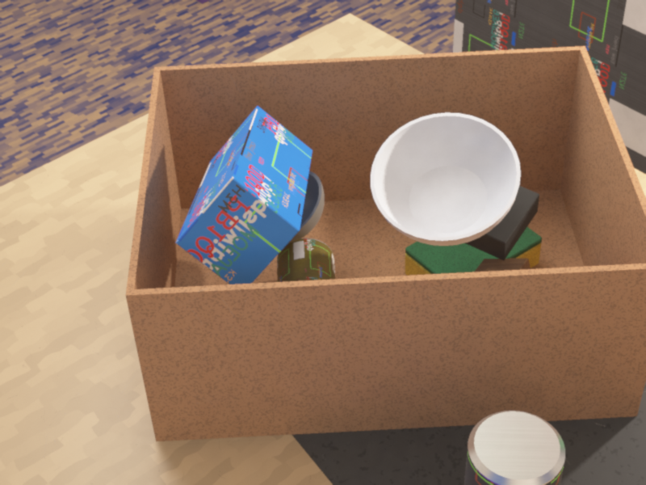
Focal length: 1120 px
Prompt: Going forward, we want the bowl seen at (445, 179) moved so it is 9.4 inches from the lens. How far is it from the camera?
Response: approximately 37.6 inches

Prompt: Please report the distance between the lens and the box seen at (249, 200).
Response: approximately 32.8 inches

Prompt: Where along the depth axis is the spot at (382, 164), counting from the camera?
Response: approximately 36.9 inches

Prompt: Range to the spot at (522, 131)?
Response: approximately 43.2 inches

